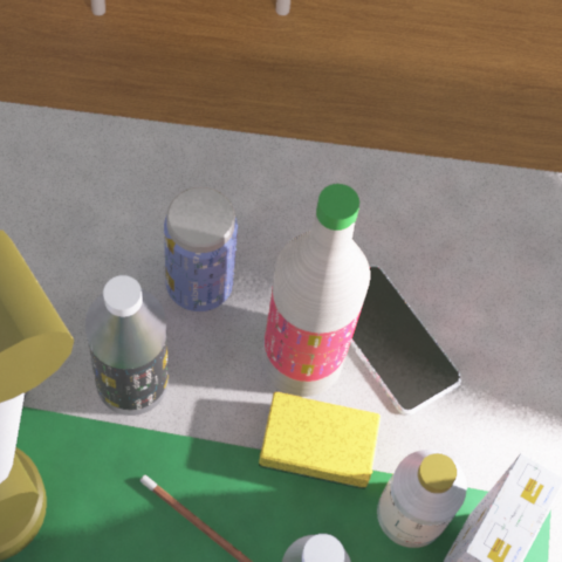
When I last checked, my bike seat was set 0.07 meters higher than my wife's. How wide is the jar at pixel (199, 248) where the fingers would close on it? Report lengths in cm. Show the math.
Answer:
Distance ≈ 105.9 cm
Edge pixels: (165, 249), (234, 249)
Span in pixels = 234 - 165 = 69 px
Focal length ≈ 1200 px
Actual span = distance * span in pixels / focal length = 105.9 * 69 / 1200 = 6.1 cm
